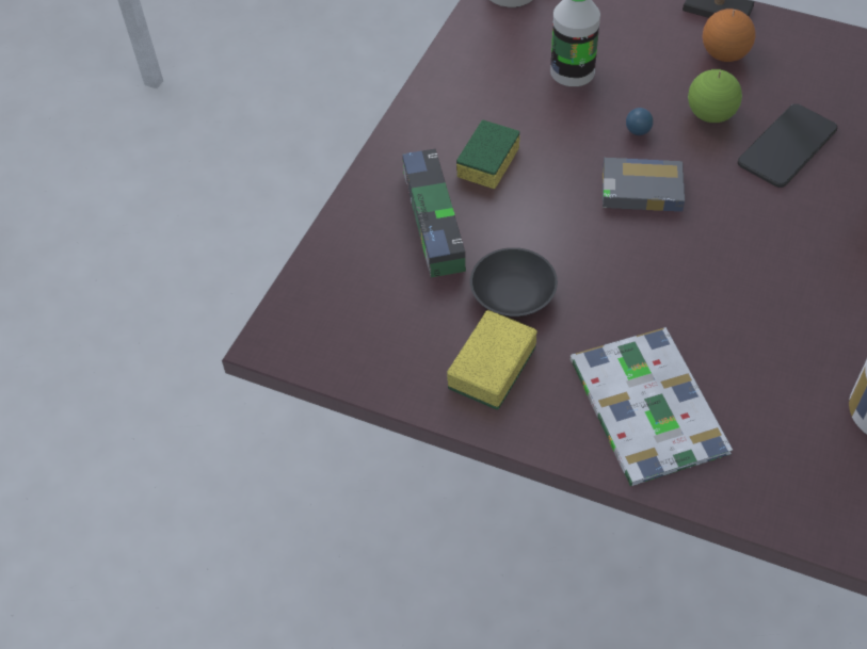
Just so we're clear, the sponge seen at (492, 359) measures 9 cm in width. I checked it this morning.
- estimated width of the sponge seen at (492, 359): 9 cm.
